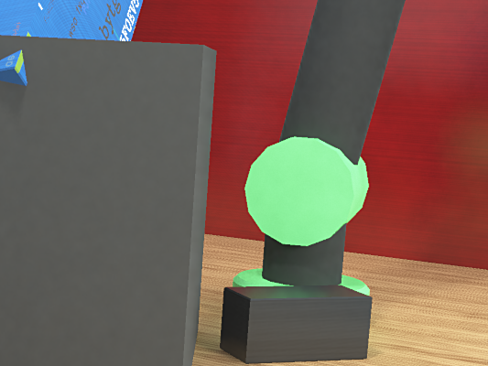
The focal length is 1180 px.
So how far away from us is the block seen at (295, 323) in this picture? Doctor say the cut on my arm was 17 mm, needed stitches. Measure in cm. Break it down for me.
Actual span: about 10.8 cm
Opposite edges: (221, 325), (369, 323)
Apparent span = sqrt((369 - 221)^2 + (325 - 323)^2) = 148 px
Distance = focal length * actual span / apparent span = 1180 * 10.8 / 148 = 86.1 cm
